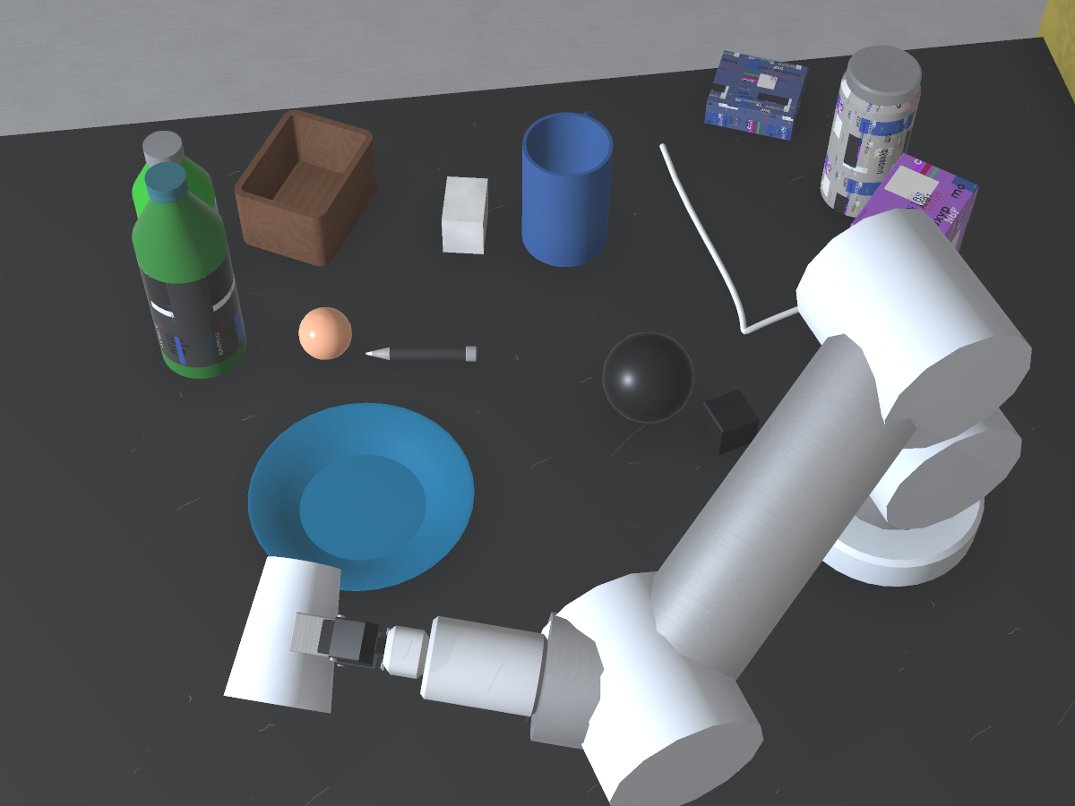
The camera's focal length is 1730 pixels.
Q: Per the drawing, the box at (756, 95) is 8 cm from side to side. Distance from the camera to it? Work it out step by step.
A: Real span = 8.0 cm, as given
Endpoints: (713, 86), (800, 104)
Span in the image = √((800 − 713)² + (104 − 86)²) = 89 px
Depth = focal length × real span / span in the image = 1730 × 8.0 / 89 = 155.5 cm
